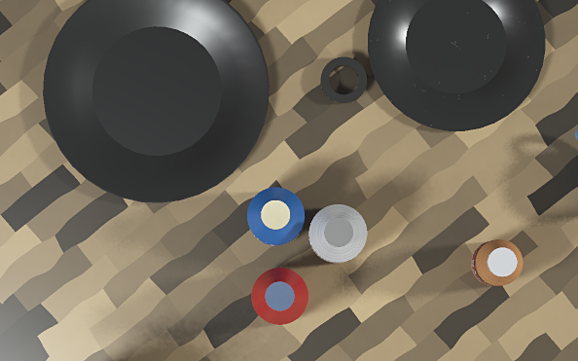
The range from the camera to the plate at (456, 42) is 10 ft.
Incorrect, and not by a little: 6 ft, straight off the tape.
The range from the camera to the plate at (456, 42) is 6 ft.
